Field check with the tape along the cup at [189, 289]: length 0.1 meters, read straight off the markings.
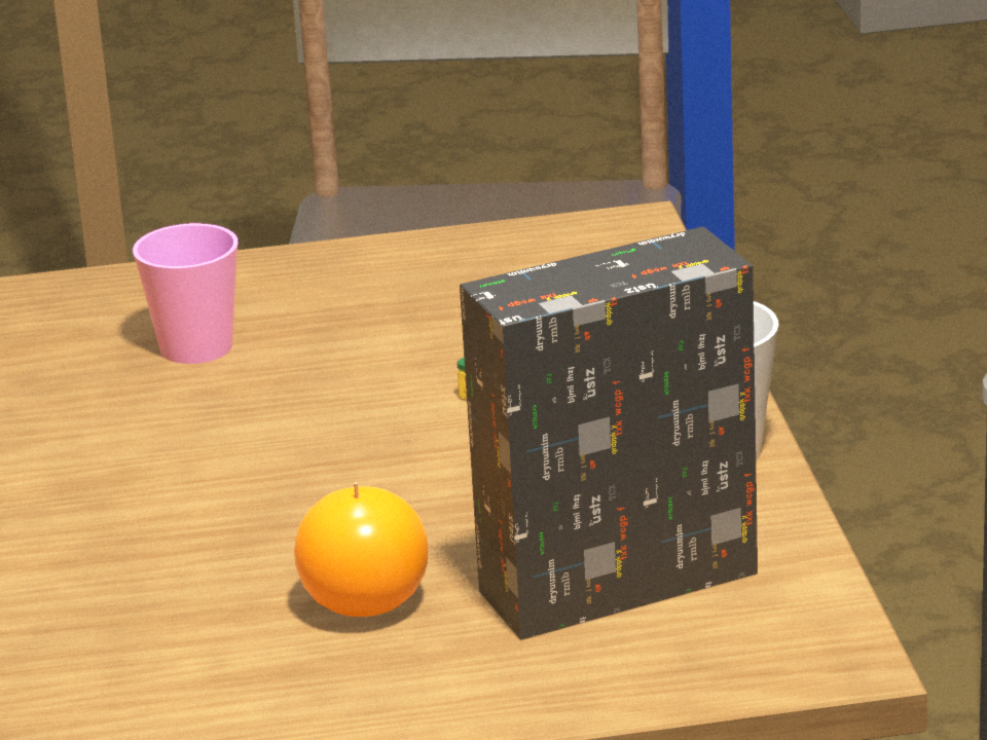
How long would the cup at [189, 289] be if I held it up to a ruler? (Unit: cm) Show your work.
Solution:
Real size ≈ 10.0 cm, as given
Answer: 10.0 cm
